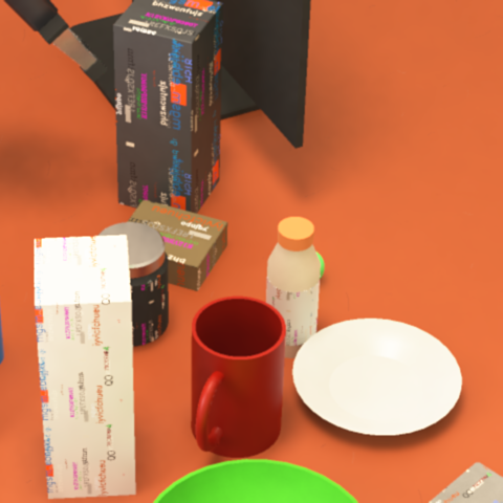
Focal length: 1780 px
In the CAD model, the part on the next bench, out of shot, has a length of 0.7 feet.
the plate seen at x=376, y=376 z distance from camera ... 5 feet.
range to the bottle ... 4.9 feet.
